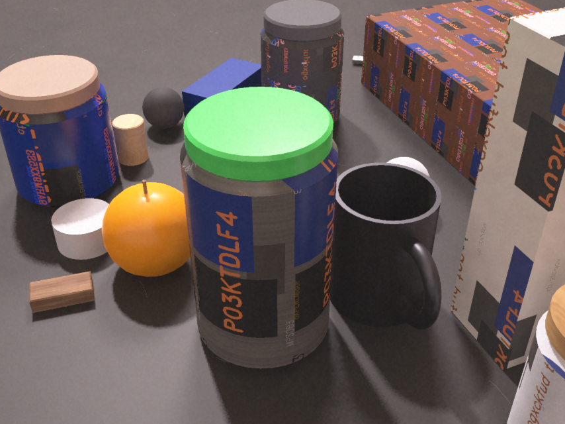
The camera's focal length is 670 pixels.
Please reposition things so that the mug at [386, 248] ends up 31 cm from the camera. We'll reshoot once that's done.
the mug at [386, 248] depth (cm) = 40
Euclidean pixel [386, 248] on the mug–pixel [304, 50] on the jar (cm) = 25
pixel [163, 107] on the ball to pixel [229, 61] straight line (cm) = 12
